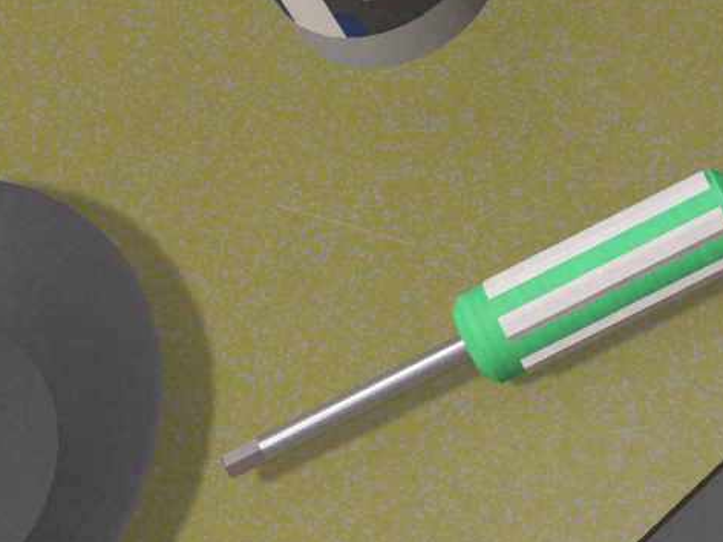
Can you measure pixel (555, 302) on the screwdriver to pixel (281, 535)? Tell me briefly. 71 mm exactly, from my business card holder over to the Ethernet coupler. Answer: About 89 mm.
